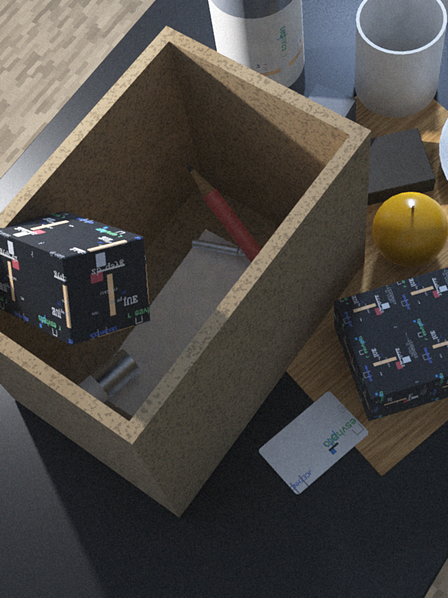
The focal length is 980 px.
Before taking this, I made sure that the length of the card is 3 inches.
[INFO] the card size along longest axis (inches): 3
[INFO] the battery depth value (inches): 30
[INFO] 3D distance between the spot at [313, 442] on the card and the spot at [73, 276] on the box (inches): 11
